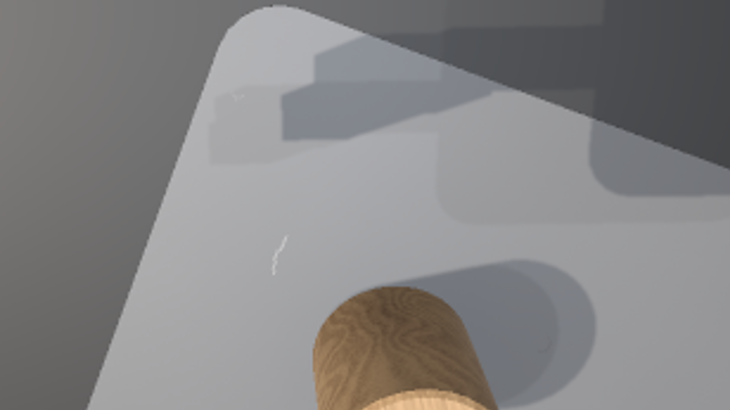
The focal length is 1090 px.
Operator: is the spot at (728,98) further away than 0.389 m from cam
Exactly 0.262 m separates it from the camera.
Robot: no
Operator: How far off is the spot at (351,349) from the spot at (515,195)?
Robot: 0.055 m
